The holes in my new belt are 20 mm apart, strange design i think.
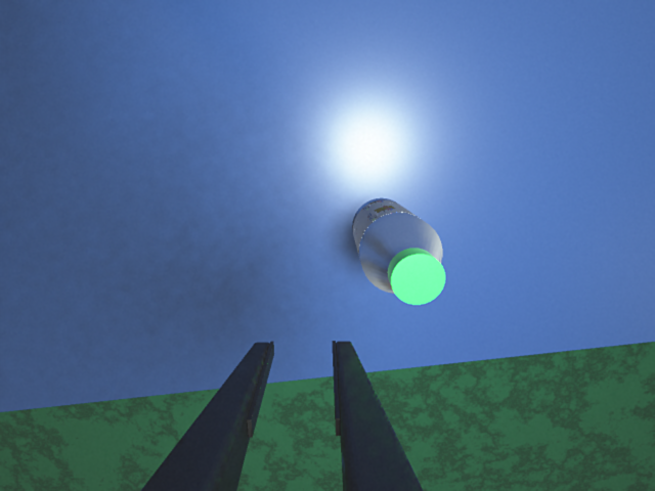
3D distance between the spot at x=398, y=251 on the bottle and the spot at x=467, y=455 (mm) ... 1364
